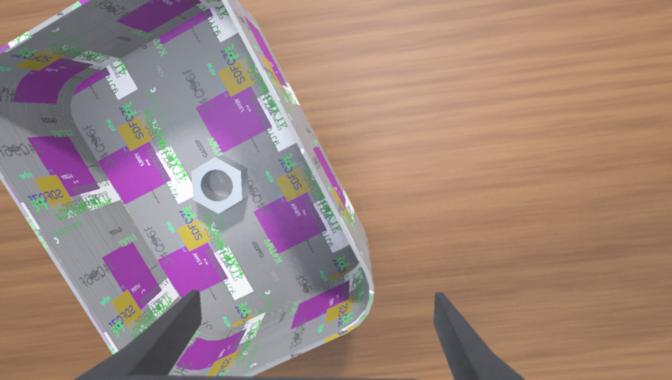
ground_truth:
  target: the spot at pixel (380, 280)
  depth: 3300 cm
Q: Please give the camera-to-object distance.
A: I think there's been a mix-up: it looks like 29.7 cm, not 3300 cm.
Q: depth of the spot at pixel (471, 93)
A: 27.3 cm
